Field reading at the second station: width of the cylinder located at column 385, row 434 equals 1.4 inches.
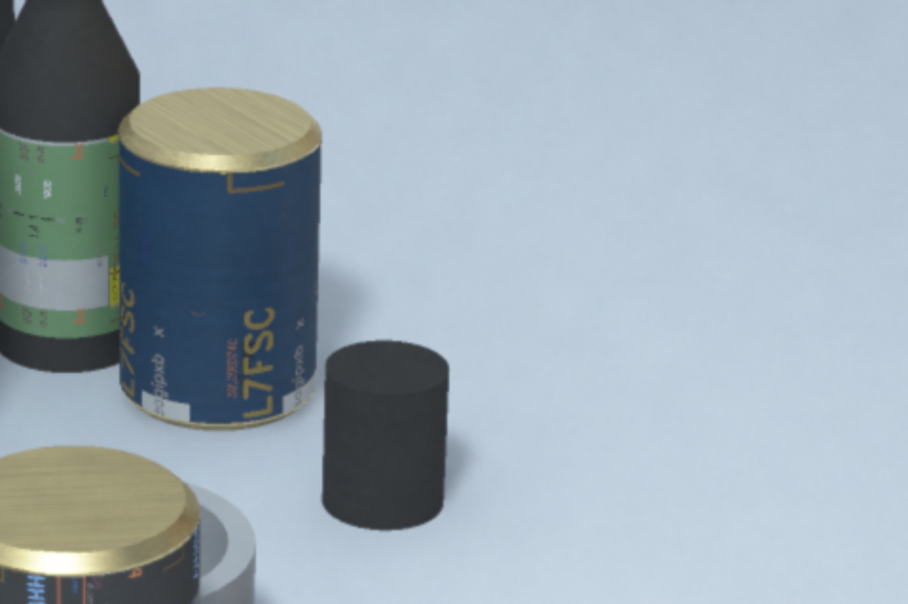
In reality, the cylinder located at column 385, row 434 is 1.4 inches wide.
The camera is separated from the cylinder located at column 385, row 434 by 39.1 inches.
